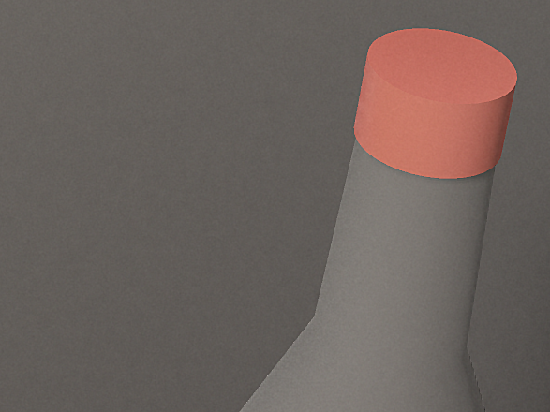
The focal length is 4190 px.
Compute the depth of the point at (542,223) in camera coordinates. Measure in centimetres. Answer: 104.2
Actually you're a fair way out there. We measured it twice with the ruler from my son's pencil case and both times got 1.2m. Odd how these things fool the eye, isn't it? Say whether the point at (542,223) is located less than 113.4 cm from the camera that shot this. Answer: nope
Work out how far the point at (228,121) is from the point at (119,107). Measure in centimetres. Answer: 3.2
